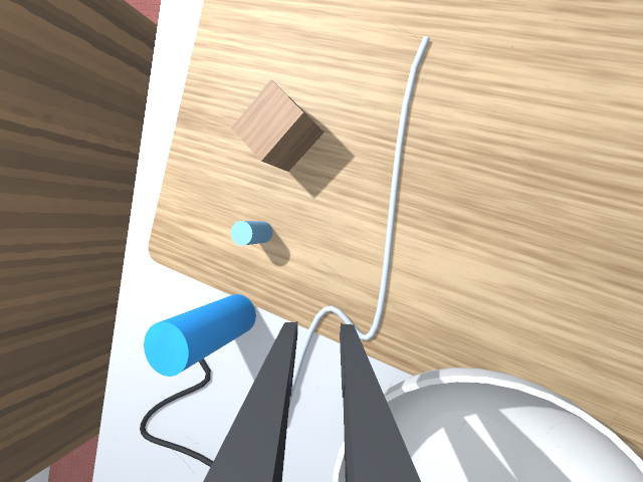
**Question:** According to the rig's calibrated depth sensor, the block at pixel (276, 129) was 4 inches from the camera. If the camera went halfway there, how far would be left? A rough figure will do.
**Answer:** 2 inches

